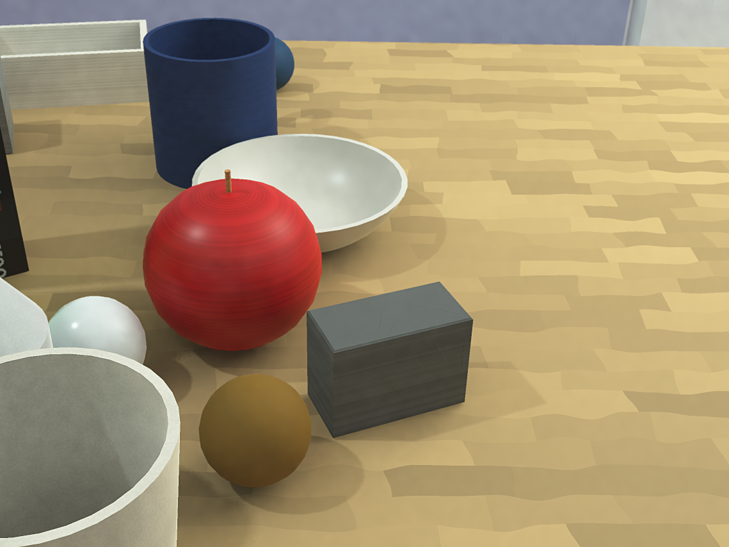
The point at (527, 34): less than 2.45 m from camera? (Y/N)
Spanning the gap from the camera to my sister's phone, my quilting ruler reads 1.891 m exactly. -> N.
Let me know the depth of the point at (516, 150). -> 0.627 m.
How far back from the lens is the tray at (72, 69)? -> 0.657 m.
